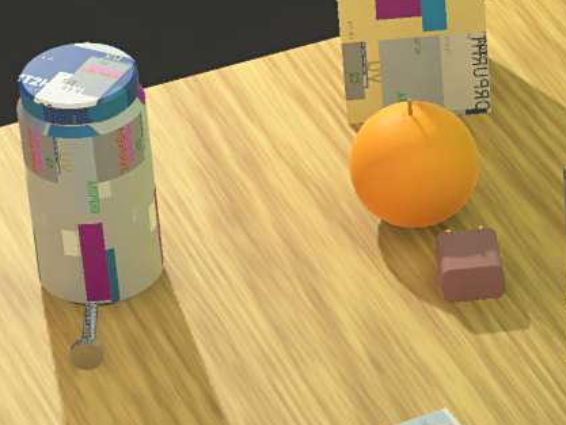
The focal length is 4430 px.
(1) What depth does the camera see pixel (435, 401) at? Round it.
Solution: approximately 2.4m
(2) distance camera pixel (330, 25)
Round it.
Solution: approximately 4.3m
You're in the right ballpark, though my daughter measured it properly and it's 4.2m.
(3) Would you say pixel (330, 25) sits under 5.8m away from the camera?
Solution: yep
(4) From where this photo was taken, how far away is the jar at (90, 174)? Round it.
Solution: approximately 2.4m
